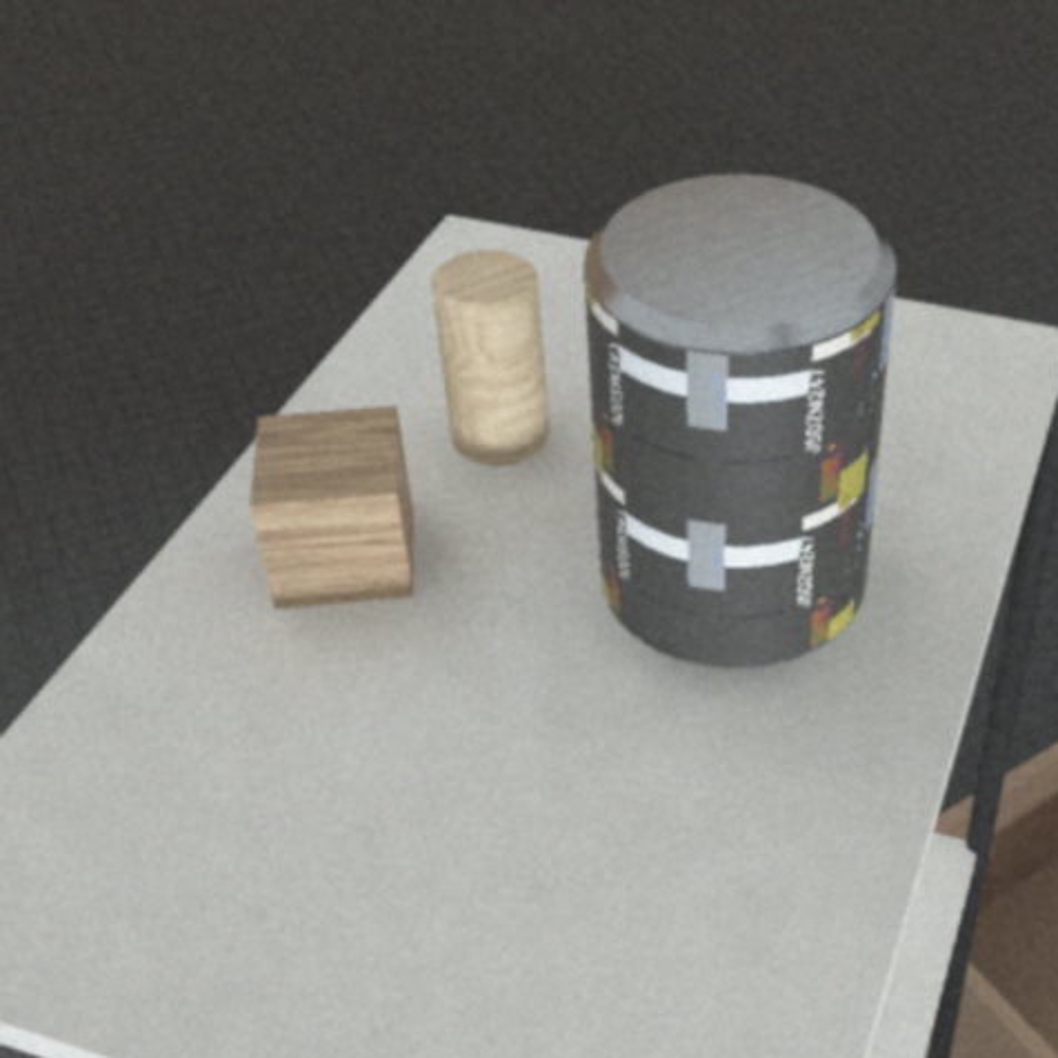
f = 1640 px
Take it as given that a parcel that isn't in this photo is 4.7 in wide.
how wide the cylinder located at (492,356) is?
Roughly 1.1 in
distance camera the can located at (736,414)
Roughly 14.7 in
